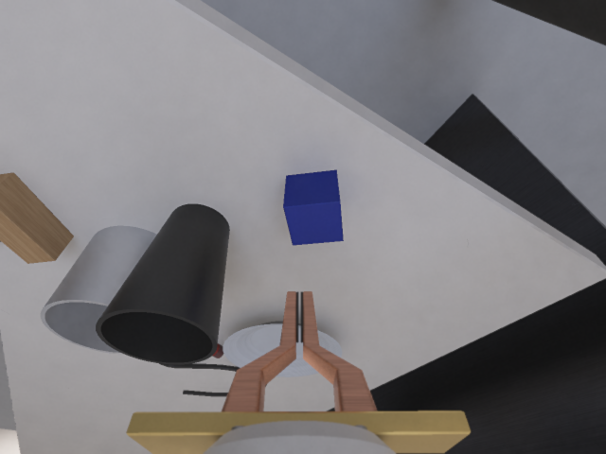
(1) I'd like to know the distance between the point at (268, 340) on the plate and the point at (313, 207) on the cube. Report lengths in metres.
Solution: Approx. 0.265 metres.
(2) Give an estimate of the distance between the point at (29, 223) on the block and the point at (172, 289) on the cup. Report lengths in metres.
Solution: Approx. 0.153 metres.
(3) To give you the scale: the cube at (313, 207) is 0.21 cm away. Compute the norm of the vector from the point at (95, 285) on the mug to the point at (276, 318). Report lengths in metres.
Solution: Approx. 0.205 metres.
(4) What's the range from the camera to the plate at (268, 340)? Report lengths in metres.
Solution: Approx. 0.412 metres.
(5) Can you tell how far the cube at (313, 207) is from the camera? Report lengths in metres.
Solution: 0.21 cm can't be right. It looks like about 0.209 metres.
